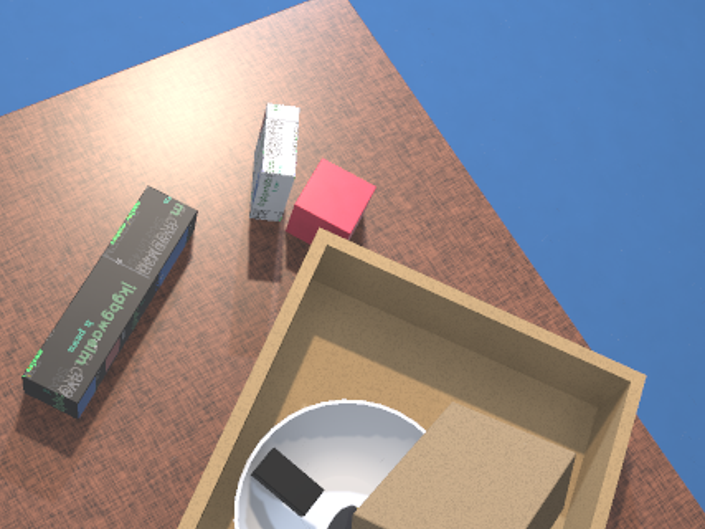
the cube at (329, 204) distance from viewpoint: 980 mm
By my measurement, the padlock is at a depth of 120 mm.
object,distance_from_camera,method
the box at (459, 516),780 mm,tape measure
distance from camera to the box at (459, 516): 780 mm
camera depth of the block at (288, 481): 878 mm
